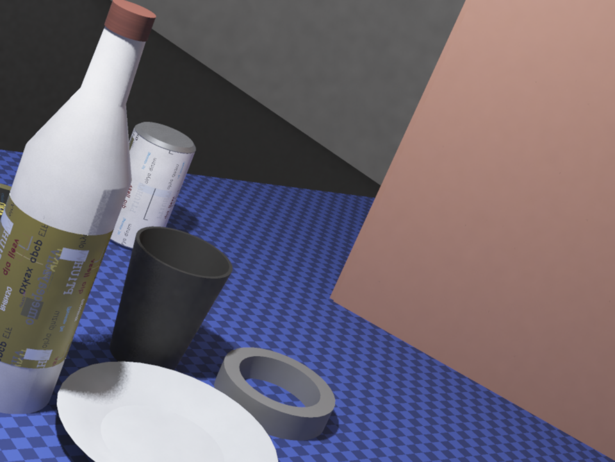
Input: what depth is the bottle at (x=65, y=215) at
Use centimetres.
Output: About 73.5 centimetres.
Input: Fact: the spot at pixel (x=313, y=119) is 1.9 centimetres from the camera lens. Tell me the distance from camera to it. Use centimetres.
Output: 1.9 centimetres can't be right. It looks like about 502.8 centimetres.
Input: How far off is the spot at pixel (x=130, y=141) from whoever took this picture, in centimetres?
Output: Maybe 111.2 centimetres.
